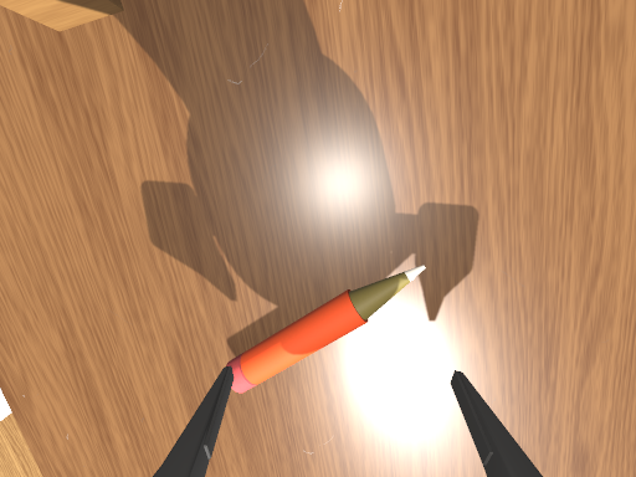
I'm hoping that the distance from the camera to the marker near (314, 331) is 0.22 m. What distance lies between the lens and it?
approx. 0.136 m
